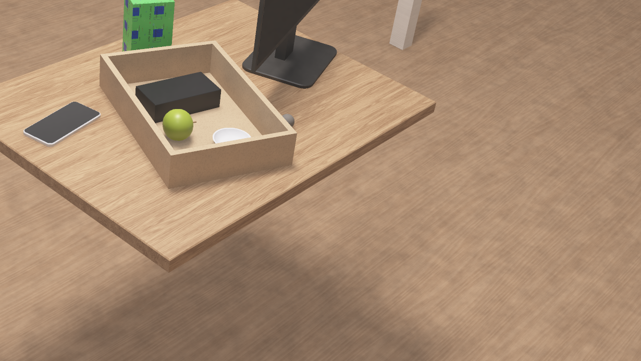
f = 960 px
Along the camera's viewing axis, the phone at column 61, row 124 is 1.87 m out.
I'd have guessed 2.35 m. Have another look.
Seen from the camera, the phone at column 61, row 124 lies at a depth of 1.87 m.
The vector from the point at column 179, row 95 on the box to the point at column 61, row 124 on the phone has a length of 0.24 m.
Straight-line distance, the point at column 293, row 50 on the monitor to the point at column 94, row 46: 1.71 m.
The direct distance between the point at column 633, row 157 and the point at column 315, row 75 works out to 1.94 m.
